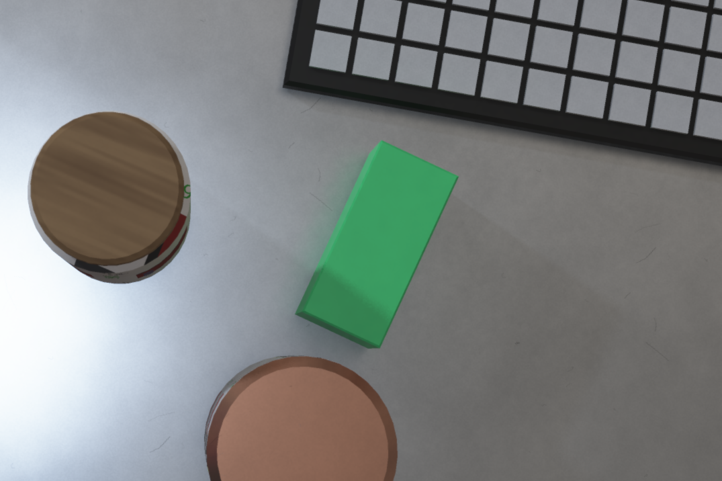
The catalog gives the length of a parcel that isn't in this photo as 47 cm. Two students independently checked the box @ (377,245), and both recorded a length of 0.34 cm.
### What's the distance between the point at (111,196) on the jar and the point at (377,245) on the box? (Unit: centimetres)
13.9 cm

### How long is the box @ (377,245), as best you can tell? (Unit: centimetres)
That 0.34 cm doesn't fit this picture. I'd estimate 8 cm.

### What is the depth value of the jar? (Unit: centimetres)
Approximately 76.9 cm.

